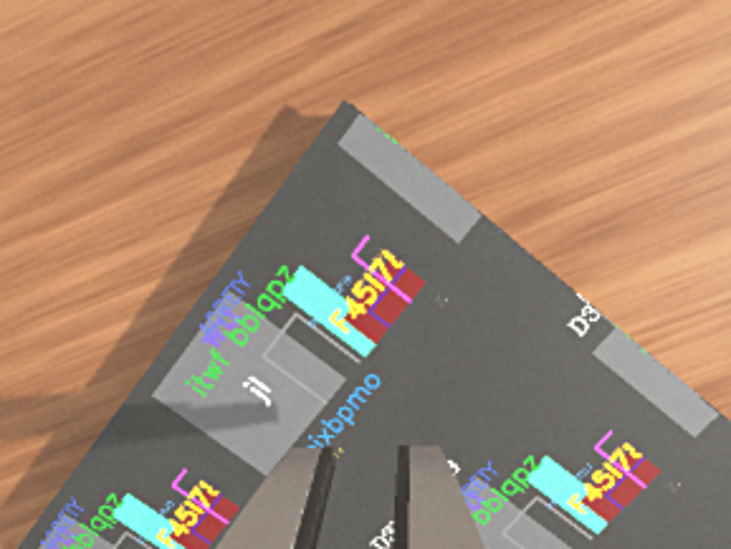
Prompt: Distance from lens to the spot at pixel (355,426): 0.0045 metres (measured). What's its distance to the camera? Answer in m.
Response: Roughly 0.163 metres. The 0.0045 metres figure must have the wrong number or unit.

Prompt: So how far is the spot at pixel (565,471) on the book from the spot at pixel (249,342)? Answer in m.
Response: Roughly 0.081 metres.

